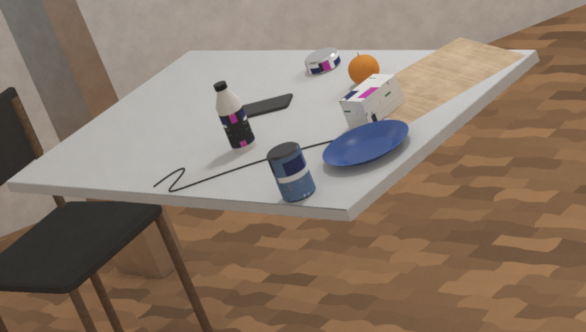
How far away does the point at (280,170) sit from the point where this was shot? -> 3.97 meters
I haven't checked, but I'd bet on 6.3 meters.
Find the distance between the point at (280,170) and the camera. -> 3.97 meters
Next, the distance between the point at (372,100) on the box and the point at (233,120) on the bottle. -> 0.33 meters
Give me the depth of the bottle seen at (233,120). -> 4.31 meters
